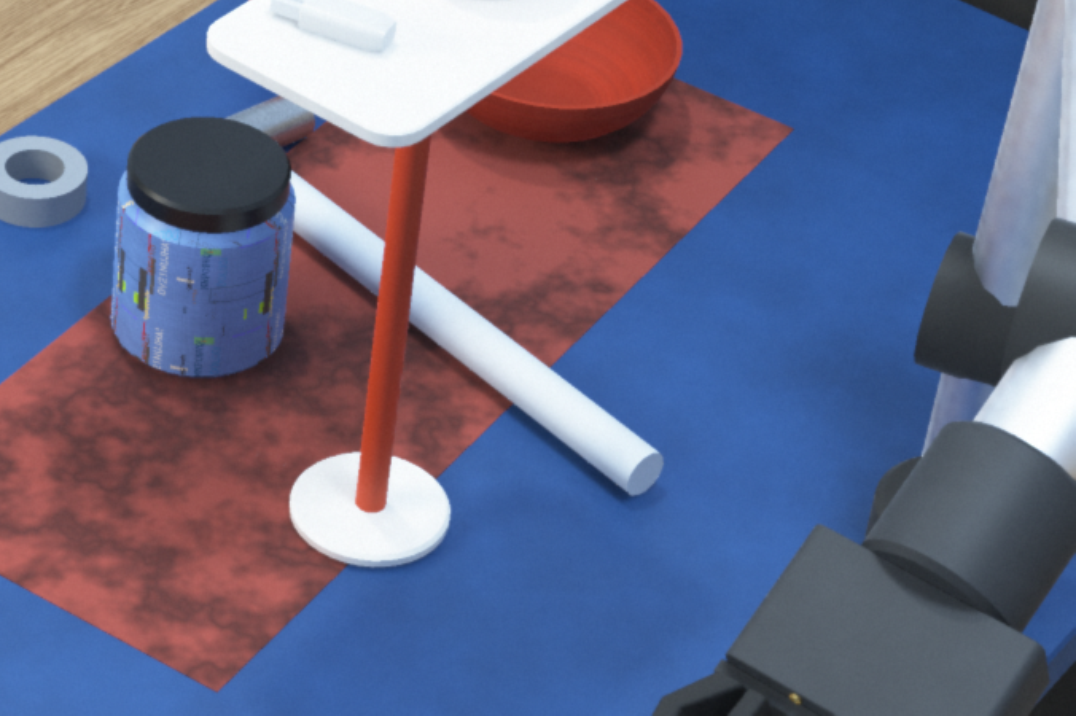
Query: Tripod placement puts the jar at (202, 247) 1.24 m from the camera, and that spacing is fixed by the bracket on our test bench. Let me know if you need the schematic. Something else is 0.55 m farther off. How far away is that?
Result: 1.79 m
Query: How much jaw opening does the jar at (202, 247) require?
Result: ~0.06 m
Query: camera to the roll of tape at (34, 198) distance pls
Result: ~1.34 m
